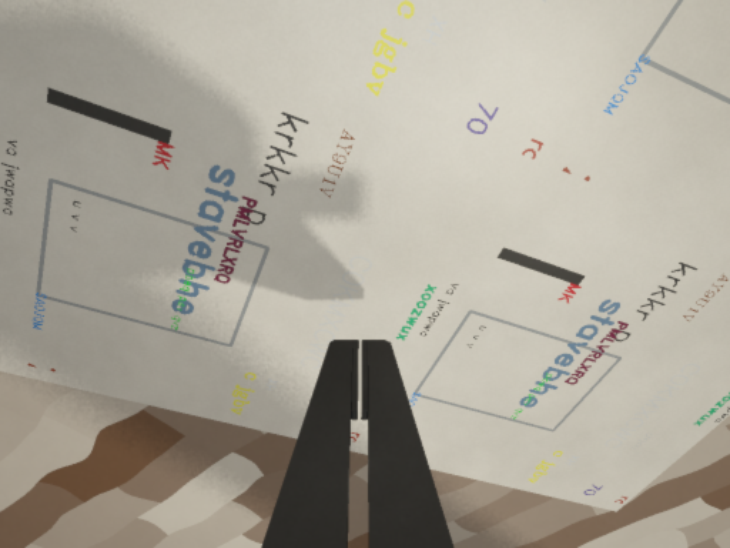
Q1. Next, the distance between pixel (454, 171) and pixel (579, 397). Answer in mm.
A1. Just about 114 mm.

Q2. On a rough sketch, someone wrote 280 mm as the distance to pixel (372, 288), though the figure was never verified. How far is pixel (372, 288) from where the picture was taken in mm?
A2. It's about 190 mm away.

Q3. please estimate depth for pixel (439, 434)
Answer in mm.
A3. The depth is 236 mm.

